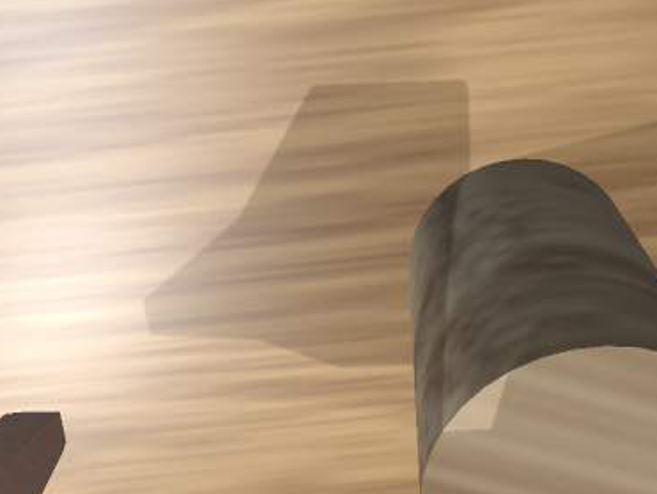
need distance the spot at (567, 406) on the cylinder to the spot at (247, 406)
Looks like 7.7 cm.
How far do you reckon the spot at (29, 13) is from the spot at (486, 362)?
About 8.1 cm apart.
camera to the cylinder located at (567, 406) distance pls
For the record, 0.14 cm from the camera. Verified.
Roughly 8.1 cm. The 0.14 cm figure must have the wrong number or unit.
